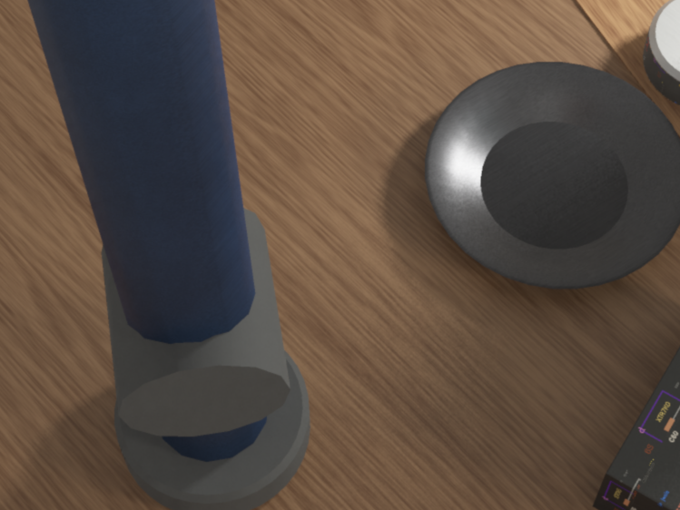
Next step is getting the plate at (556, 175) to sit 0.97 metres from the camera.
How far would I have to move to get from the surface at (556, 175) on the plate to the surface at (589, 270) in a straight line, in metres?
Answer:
0.082
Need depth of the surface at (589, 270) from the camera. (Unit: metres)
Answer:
1.051
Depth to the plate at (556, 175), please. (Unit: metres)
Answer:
1.099
